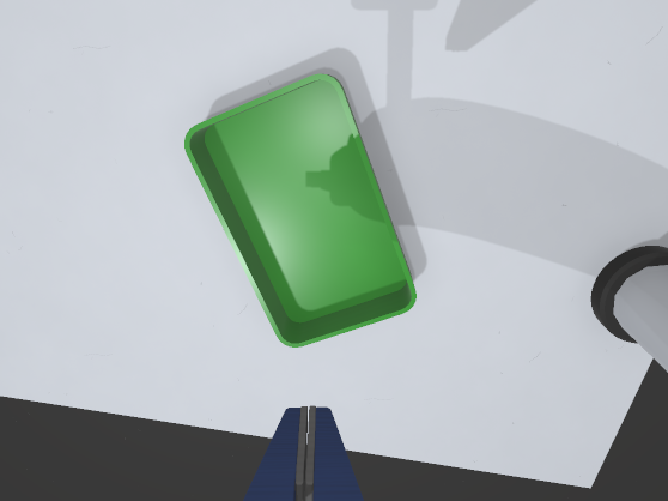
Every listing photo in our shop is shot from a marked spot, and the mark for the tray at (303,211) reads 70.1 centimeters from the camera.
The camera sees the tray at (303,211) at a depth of 70.1 centimeters.
